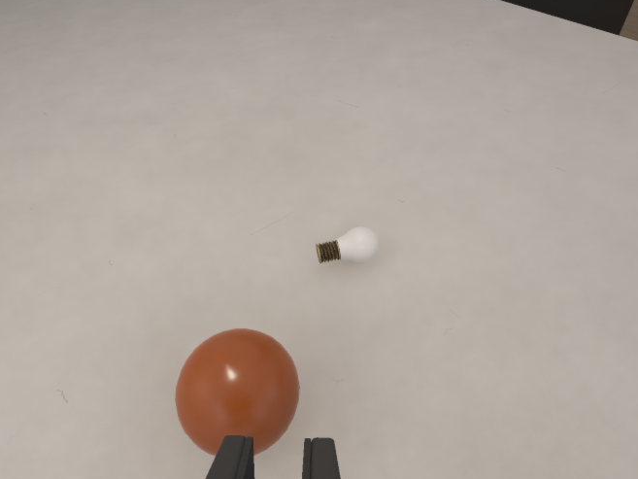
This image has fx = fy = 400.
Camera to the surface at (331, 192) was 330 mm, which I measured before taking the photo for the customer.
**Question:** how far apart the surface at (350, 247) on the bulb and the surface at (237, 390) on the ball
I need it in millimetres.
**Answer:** 125 mm.

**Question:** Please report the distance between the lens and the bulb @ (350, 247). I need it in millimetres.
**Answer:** 260 mm.

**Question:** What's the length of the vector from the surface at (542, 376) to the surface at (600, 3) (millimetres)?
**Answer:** 1269 mm.

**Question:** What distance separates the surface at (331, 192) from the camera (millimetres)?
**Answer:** 330 mm.

